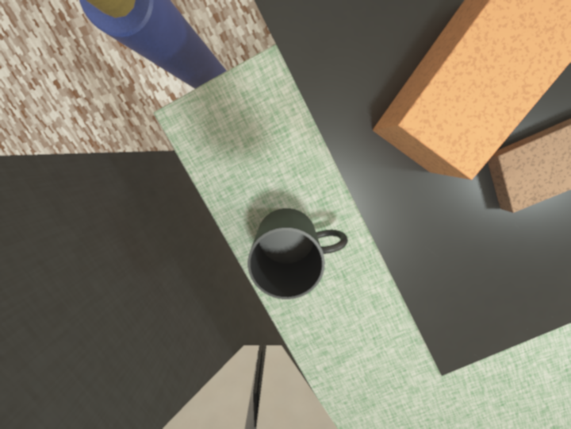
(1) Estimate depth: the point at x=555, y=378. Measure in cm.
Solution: 46.5cm
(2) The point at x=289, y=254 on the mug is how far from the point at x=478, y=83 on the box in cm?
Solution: 30.4cm
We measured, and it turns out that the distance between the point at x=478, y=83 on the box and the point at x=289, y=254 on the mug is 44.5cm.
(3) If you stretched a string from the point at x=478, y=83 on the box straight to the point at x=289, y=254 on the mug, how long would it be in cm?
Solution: 44.5cm
